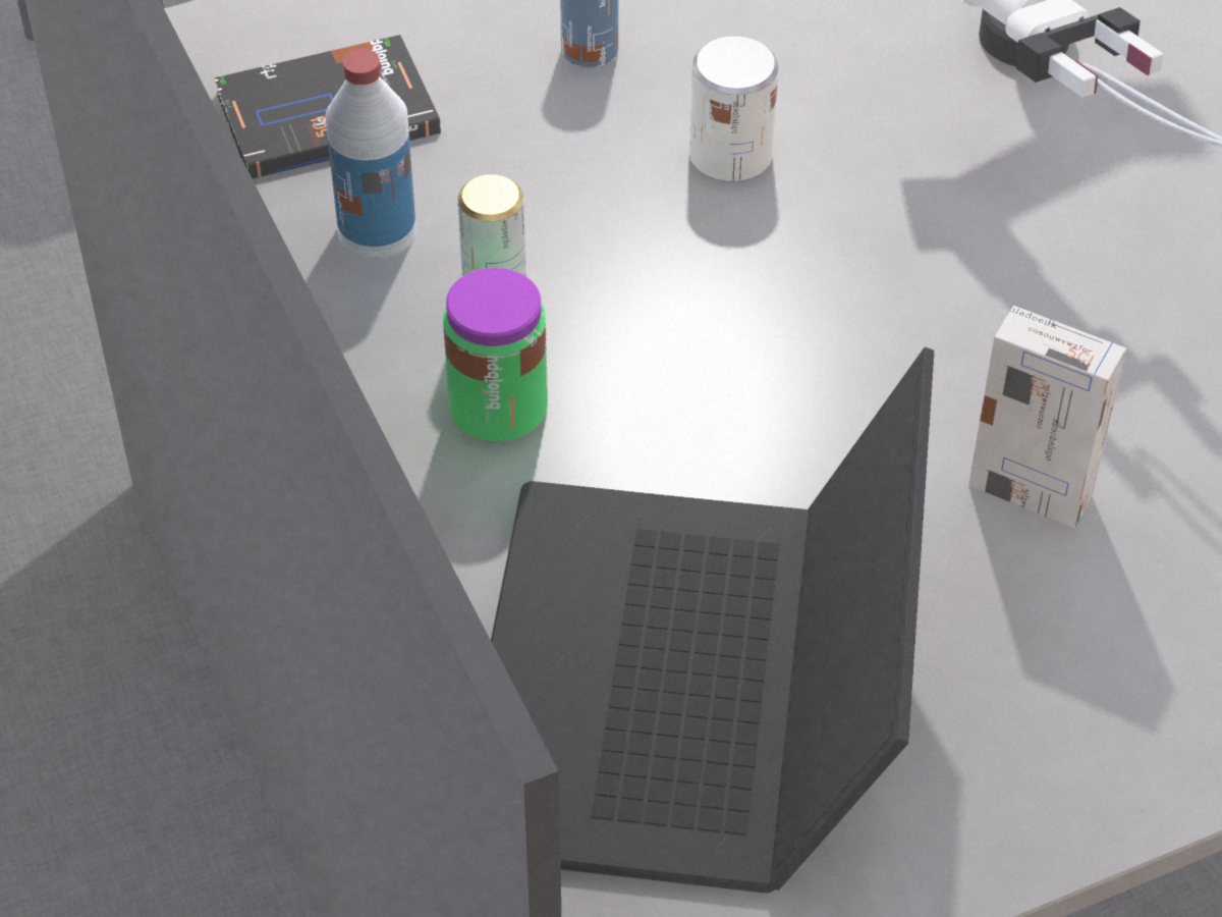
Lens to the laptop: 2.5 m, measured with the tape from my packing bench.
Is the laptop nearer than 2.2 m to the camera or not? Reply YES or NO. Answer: NO
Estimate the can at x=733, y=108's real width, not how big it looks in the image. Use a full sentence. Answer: For the can at x=733, y=108, the width is 0.1 m.
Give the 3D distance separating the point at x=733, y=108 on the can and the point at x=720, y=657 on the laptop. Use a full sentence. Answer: Measured point to point, the point at x=733, y=108 on the can and the point at x=720, y=657 on the laptop are 0.7 m apart.
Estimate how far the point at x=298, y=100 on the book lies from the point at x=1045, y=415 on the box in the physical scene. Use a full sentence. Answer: The distance from the point at x=1045, y=415 on the box to the point at x=298, y=100 on the book is 1 m.
